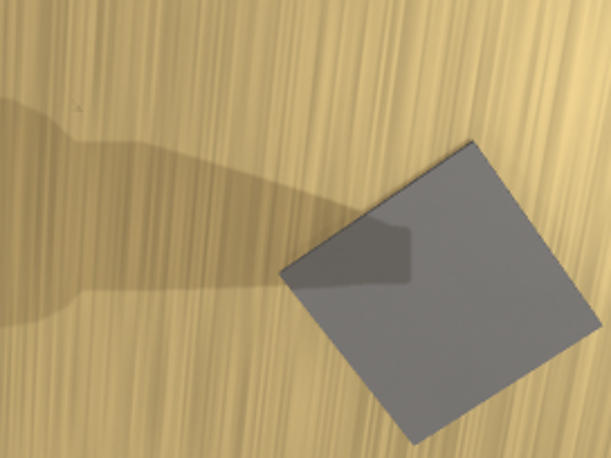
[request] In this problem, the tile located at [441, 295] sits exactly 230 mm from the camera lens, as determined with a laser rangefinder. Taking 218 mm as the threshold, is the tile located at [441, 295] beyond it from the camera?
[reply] Yes.
